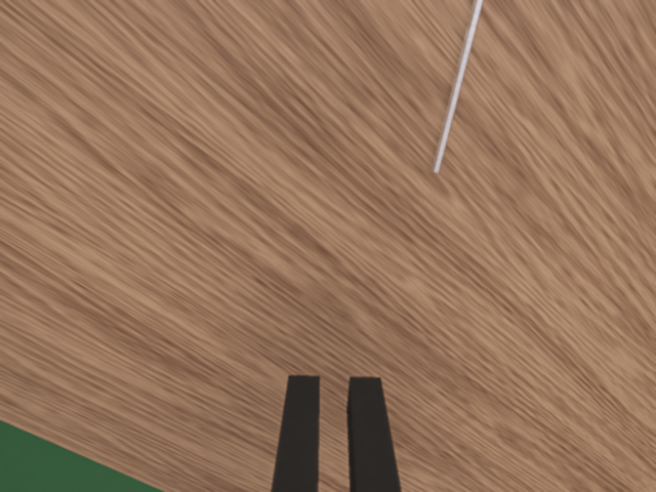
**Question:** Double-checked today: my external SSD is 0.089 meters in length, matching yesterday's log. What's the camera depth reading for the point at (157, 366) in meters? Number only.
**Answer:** 0.257

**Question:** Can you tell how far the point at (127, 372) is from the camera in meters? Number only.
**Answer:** 0.26

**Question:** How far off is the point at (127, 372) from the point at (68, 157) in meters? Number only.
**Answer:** 0.126

